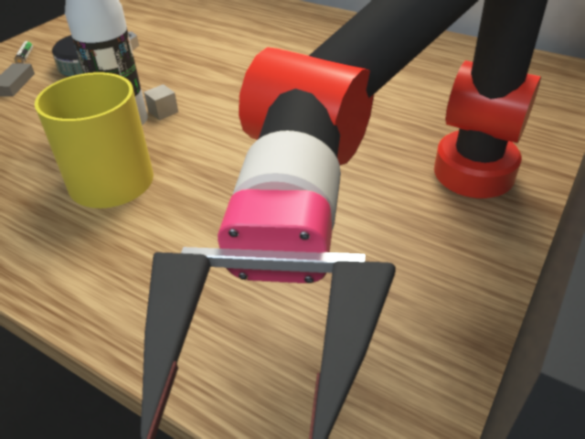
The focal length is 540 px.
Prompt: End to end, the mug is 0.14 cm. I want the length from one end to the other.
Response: That 0.14 cm doesn't fit this picture. I'd estimate 0.137 m.

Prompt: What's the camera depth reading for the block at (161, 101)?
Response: 0.665 m

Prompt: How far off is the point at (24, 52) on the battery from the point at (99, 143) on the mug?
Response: 0.406 m

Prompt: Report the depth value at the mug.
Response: 0.506 m

